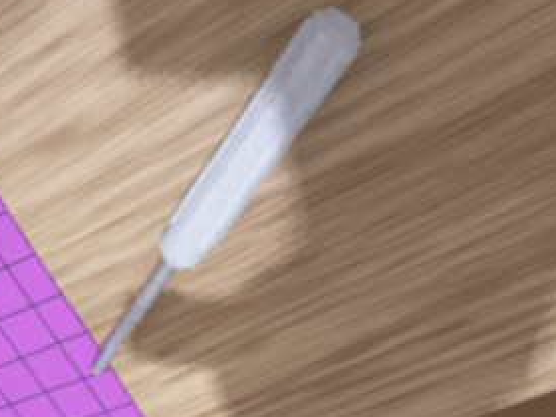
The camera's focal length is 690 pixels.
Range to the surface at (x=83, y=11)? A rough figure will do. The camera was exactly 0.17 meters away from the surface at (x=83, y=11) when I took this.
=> 0.17 meters
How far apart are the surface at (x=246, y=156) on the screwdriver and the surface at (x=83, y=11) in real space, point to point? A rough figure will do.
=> 0.05 meters
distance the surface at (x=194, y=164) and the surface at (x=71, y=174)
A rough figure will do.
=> 0.03 meters
